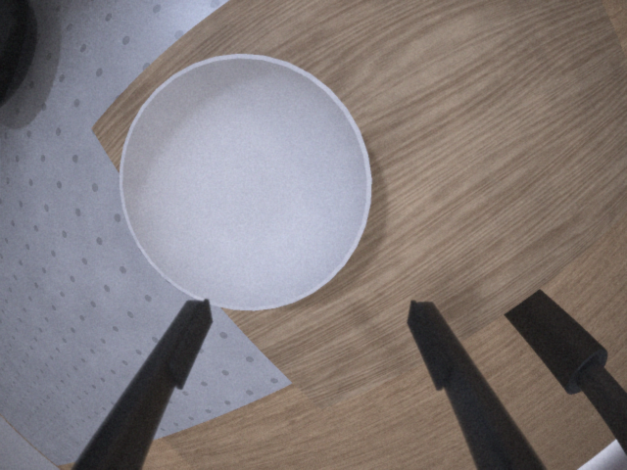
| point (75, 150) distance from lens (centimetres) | 22.6 |
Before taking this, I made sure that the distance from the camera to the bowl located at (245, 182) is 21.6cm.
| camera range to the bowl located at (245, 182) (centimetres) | 21.6 |
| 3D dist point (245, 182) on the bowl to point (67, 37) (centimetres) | 23.6 |
